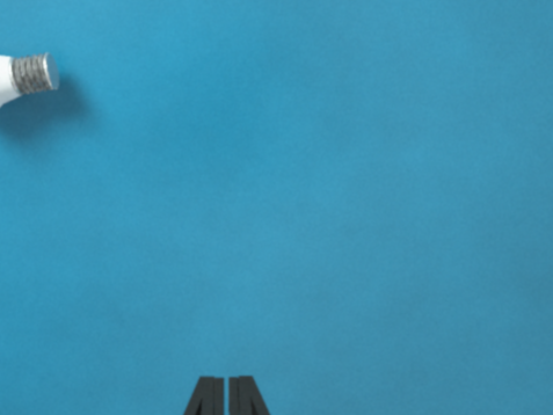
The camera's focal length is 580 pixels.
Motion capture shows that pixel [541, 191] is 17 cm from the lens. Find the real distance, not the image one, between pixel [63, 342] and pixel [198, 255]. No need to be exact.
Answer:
5 cm
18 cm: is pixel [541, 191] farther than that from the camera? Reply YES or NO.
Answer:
NO
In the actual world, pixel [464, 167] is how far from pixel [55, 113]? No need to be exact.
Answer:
11 cm
